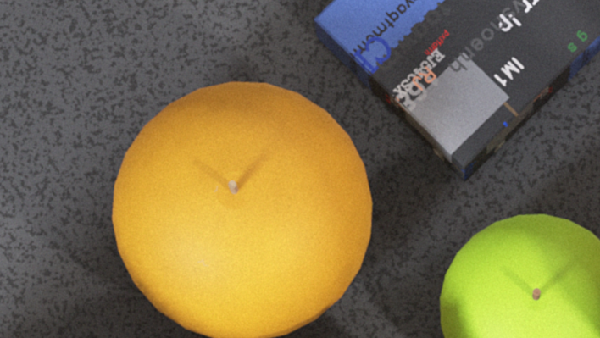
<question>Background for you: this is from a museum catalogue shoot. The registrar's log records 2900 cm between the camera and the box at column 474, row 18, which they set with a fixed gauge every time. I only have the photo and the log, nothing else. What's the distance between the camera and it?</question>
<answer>About 119.2 cm, going by the photo. Is 2900 cm a typo?</answer>
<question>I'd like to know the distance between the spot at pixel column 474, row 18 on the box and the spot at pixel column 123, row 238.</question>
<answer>about 13.9 cm</answer>
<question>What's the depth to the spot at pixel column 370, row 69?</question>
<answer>about 119.1 cm</answer>
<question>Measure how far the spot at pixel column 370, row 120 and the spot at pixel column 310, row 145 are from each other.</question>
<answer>about 7.4 cm</answer>
